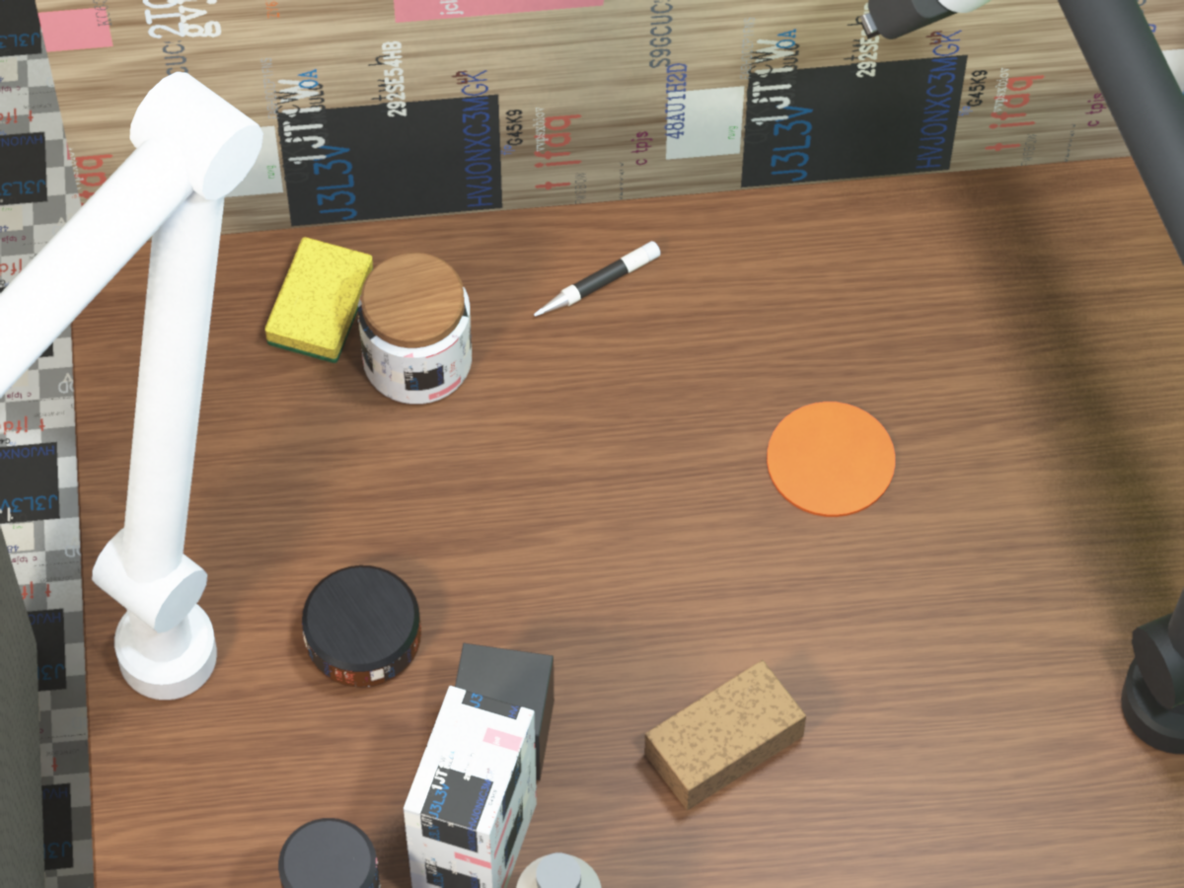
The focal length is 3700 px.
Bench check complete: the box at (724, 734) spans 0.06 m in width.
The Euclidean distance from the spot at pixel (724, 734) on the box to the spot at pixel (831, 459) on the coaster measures 0.25 m.
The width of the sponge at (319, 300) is 0.06 m.
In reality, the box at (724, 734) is 0.06 m wide.
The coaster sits 2.72 m from the camera.
